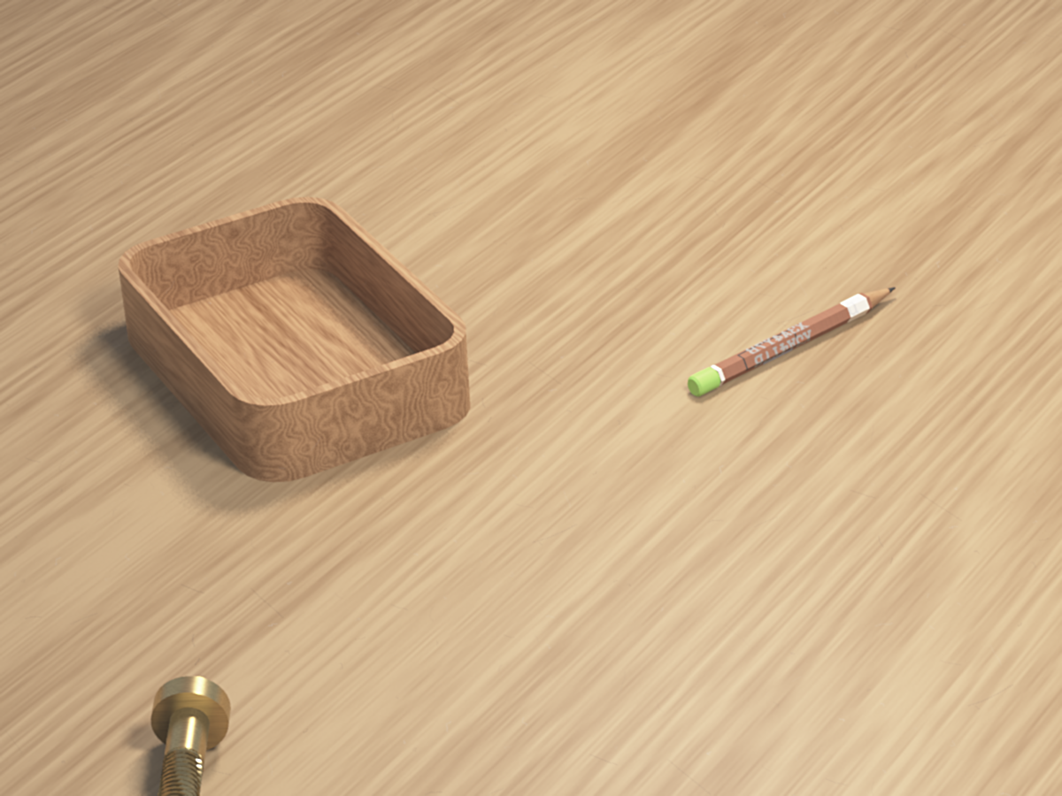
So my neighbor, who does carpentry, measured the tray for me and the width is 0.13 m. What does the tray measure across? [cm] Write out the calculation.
Physical size = 13.0 cm, as given
Answer: 13.0 cm
